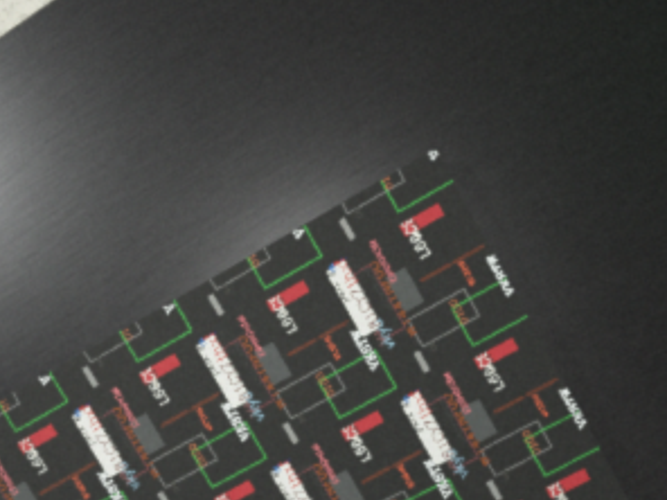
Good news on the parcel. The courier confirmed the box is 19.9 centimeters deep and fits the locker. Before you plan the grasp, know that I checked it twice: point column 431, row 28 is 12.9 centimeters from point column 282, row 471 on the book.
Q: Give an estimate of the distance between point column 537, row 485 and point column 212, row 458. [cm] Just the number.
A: 9
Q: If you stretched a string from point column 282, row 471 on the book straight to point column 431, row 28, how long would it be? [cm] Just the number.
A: 12.9
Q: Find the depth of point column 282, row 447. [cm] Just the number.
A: 16
